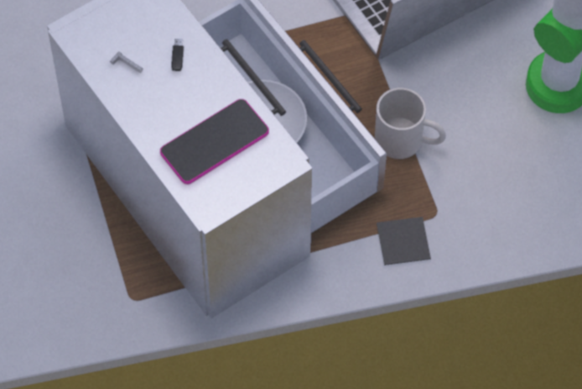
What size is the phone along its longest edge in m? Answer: 0.14 m
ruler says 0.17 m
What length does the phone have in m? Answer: 0.17 m
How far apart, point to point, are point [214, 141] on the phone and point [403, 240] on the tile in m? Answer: 0.46 m
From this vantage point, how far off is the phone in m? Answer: 3.26 m
